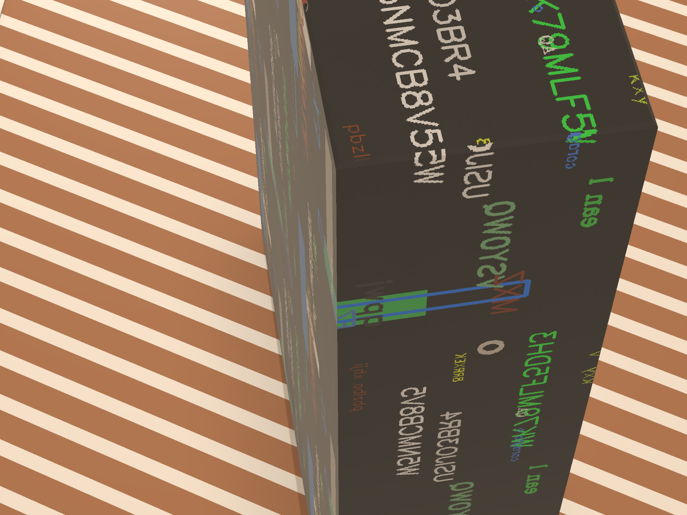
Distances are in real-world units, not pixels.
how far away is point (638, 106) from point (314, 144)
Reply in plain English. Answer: Around 2.5 in, point to point.
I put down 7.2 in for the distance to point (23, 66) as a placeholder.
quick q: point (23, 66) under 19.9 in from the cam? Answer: no
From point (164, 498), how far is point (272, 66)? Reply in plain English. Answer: It comes to 7.7 in.
